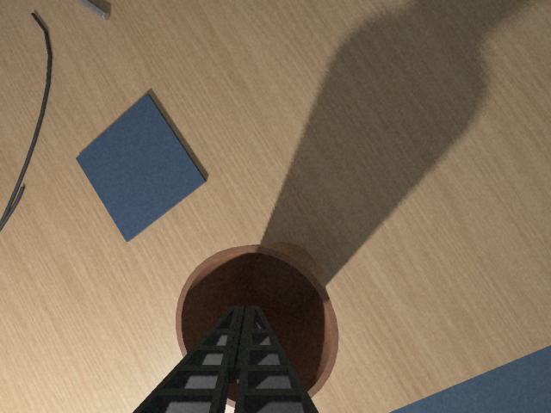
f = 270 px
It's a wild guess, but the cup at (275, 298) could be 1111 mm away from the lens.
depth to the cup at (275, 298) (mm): 201
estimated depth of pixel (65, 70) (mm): 240
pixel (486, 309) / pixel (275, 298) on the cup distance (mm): 141
